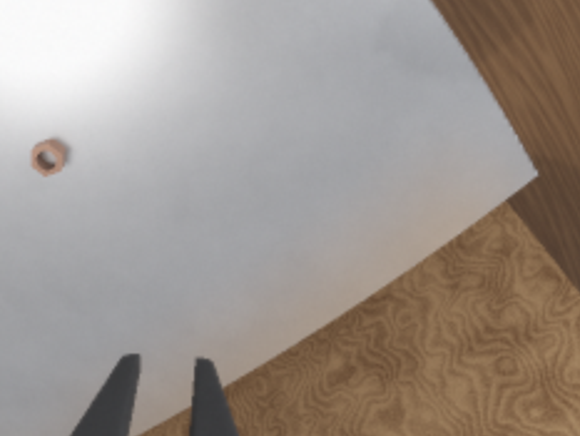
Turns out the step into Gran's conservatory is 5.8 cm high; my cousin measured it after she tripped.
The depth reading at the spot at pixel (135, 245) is 36 cm.
